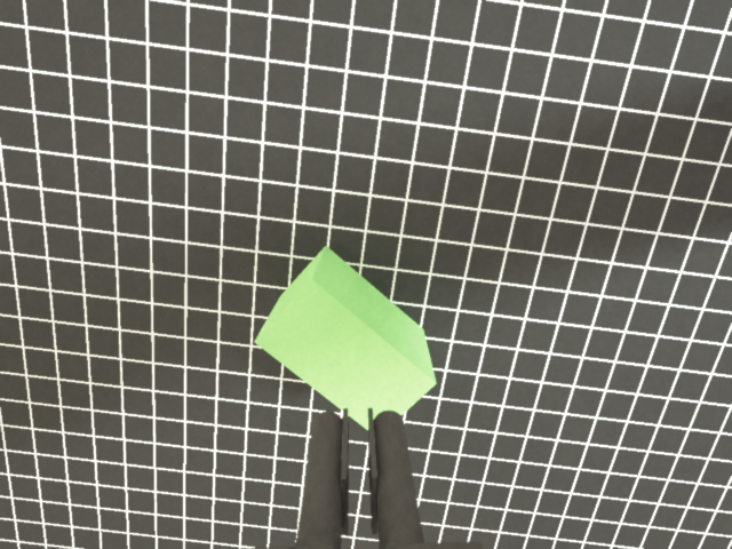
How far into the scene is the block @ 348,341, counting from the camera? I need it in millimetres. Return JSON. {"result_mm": 198}
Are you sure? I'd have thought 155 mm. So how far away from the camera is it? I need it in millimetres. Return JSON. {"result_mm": 198}
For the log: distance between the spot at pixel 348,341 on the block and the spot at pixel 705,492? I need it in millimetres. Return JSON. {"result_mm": 267}
